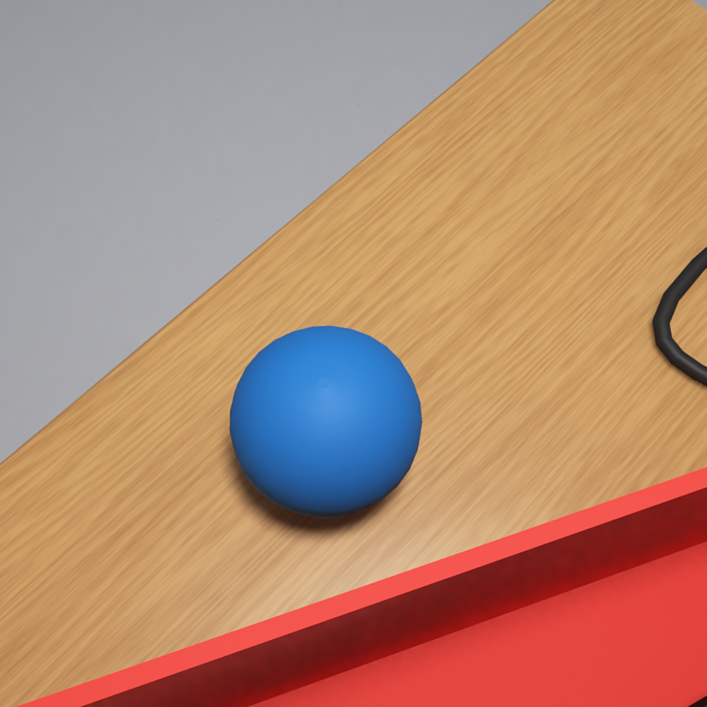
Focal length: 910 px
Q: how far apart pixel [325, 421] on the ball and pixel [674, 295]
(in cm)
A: 17
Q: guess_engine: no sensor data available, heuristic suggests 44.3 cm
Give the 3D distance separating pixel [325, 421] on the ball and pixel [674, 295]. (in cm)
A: 17
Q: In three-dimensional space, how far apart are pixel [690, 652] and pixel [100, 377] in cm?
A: 96.8
